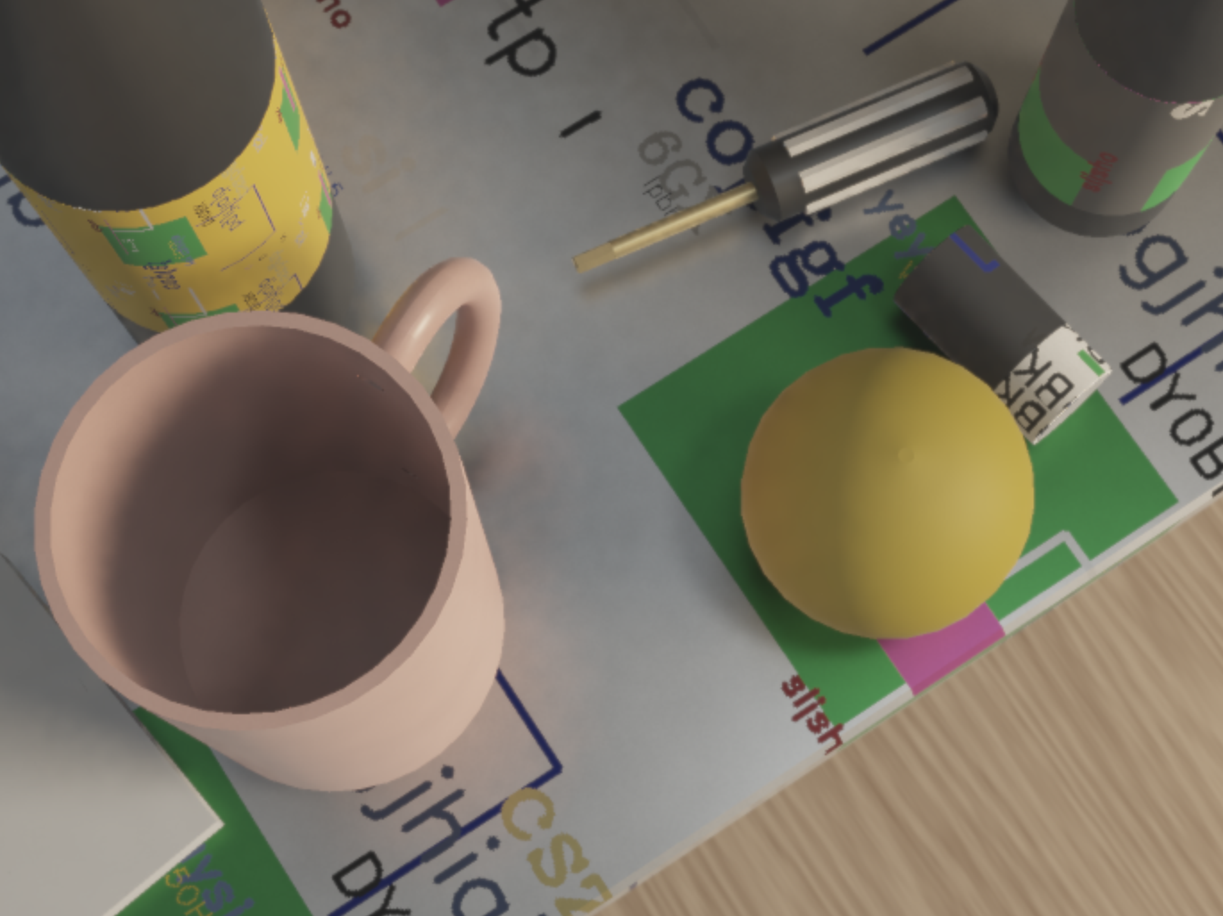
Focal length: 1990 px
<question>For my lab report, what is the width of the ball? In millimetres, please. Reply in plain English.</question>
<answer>Probably around 64 mm.</answer>
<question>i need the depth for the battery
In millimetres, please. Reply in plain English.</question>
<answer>Somewhere near 475 mm.</answer>
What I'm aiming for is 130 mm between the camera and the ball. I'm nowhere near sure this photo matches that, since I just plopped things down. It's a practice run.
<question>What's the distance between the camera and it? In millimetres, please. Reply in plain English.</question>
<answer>It's roughly 424 mm from the lens.</answer>
